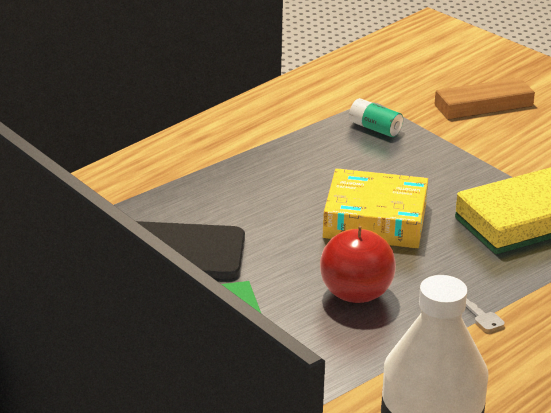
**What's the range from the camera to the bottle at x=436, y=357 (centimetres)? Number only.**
101.7

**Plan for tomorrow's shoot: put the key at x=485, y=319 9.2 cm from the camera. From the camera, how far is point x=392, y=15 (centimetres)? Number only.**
328.7

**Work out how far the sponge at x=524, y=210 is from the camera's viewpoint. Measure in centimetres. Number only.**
144.9

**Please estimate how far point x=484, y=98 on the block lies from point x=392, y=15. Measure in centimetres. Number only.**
166.2

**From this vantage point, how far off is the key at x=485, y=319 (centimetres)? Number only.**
134.8

